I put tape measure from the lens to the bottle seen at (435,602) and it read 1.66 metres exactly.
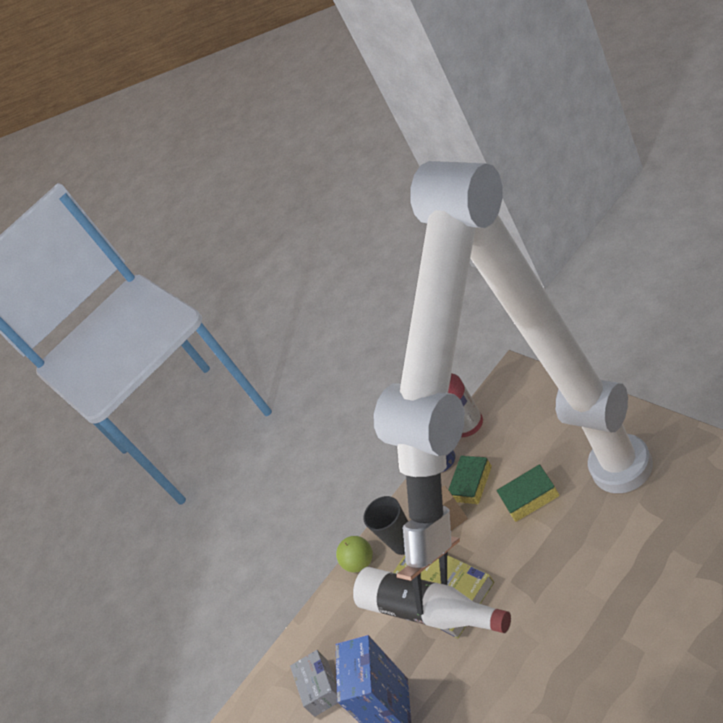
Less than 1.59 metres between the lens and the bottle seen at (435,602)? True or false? false
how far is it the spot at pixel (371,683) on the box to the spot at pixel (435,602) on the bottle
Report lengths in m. 0.3
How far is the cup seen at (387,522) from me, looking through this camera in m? 2.25
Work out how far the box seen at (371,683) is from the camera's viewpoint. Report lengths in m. 1.88
